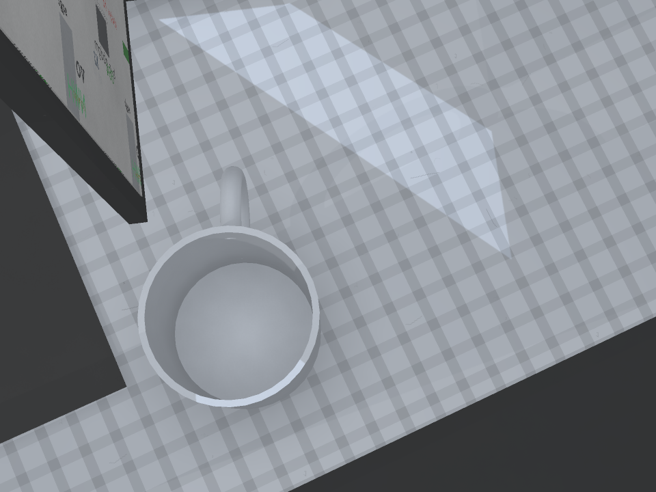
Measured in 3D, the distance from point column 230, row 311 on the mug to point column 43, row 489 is 13 centimetres.
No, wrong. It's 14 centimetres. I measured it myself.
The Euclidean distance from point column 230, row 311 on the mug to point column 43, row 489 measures 14 centimetres.
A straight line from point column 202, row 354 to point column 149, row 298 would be 9 centimetres long.
